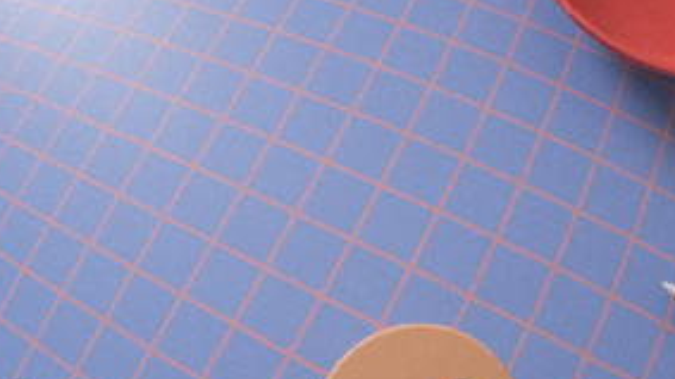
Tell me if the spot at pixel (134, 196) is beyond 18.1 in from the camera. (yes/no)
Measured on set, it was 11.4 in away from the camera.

no

